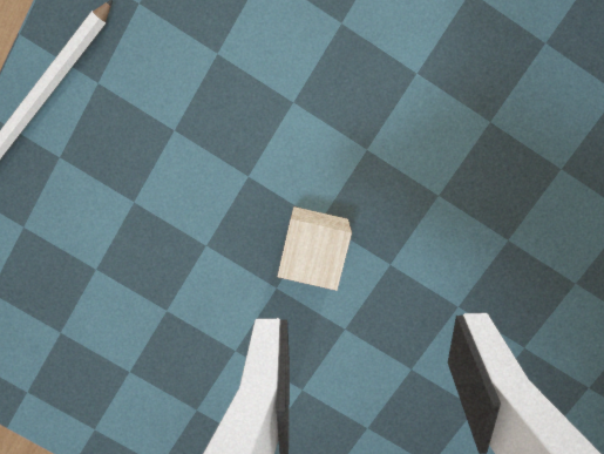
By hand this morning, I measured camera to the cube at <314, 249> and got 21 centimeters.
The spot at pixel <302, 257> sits 21 centimeters from the camera.
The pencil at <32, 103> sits 22 centimeters from the camera.
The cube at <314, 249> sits 21 centimeters from the camera.
